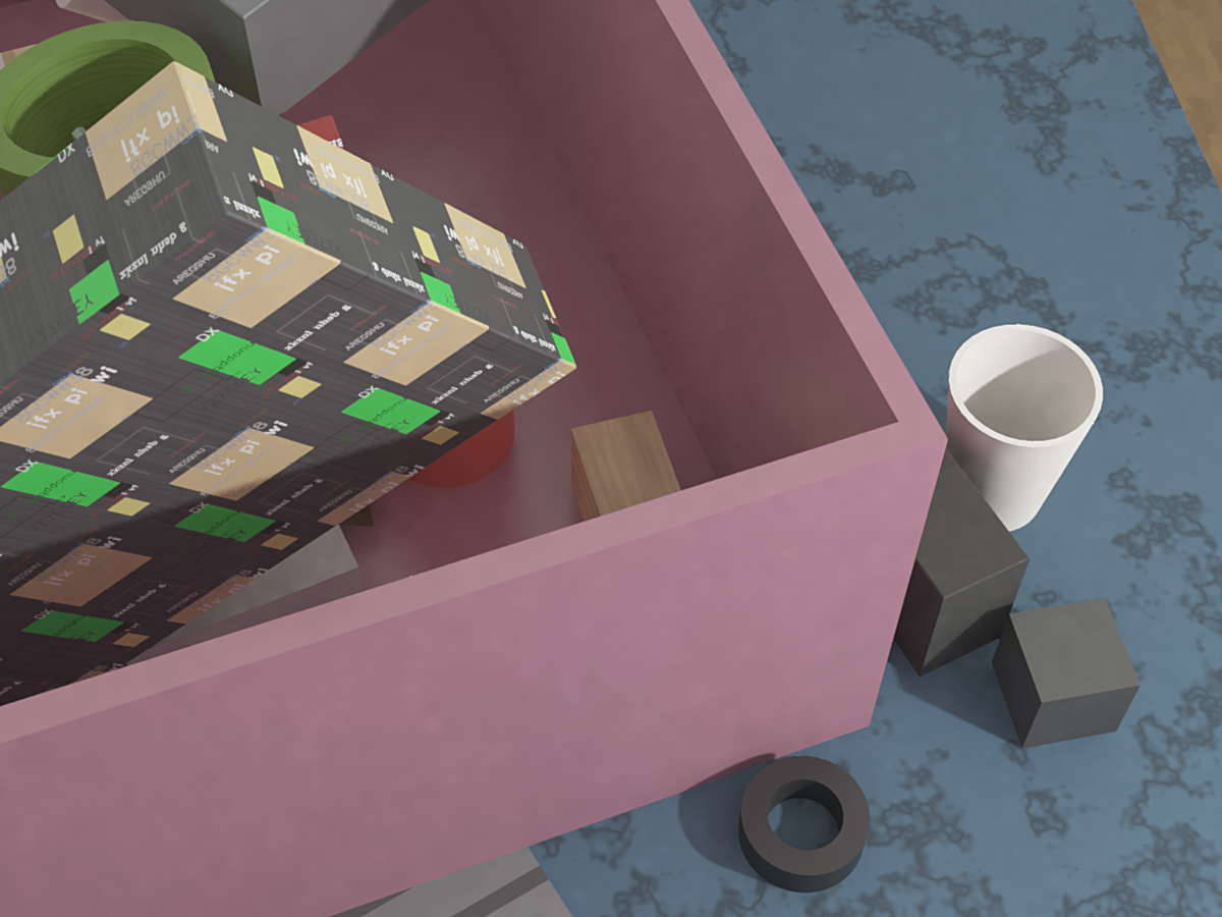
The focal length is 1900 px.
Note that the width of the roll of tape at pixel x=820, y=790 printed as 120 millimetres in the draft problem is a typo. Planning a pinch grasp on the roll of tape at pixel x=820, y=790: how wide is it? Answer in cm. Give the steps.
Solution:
Distance from the camera ≈ 79.3 cm
Edges: (741, 805), (865, 842)
Size in pixels = √((865 - 741)² + (842 - 805)²) = 129 px
Physical size = distance from the camera · size in pixels / focal length = 79.3 · 129 / 1900 = 5.4 cm
